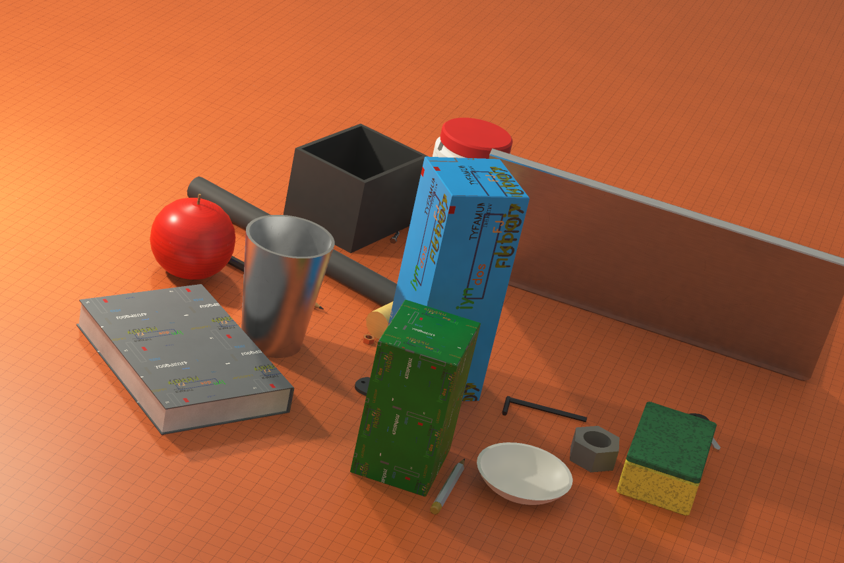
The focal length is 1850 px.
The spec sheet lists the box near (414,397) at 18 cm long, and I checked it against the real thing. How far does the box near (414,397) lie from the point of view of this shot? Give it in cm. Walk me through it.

True size ≈ 18.0 cm (given)
Edge pixels: (392, 485), (435, 308)
Size in the image = √((435 - 392)² + (485 - 308)²) = 182 px
Distance = focal length · true size / size in the image = 1850 · 18.0 / 182 = 183.0 cm
